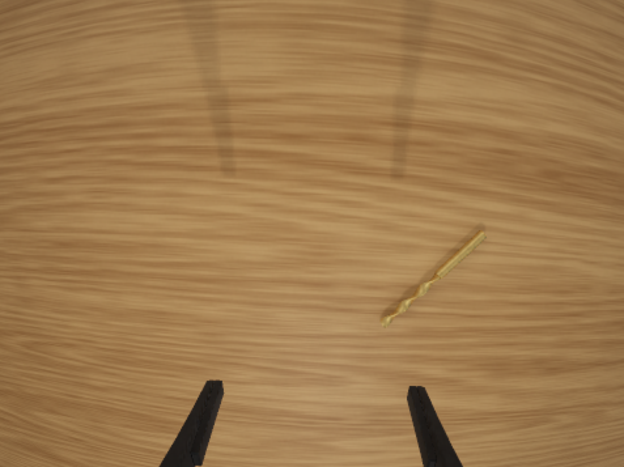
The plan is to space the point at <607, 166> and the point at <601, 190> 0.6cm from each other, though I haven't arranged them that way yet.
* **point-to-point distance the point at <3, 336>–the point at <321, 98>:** 22.6cm.
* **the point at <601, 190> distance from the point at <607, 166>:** 1.2cm.
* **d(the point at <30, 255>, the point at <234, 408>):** 13.4cm.
